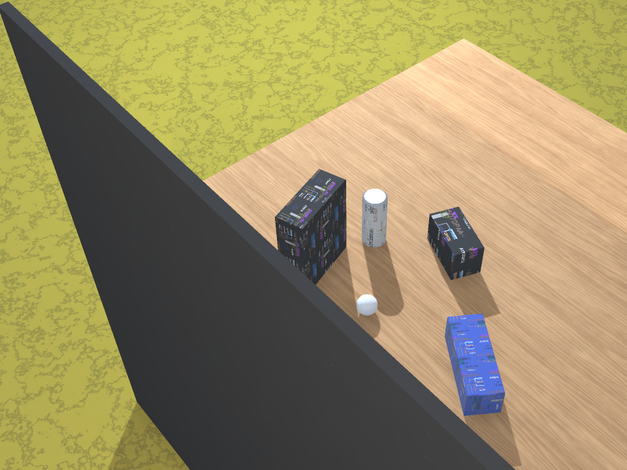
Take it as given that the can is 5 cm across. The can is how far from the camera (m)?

The distance from the camera to the can is 1.73 m.

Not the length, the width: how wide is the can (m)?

Measured across, the can comes to 0.05 m.

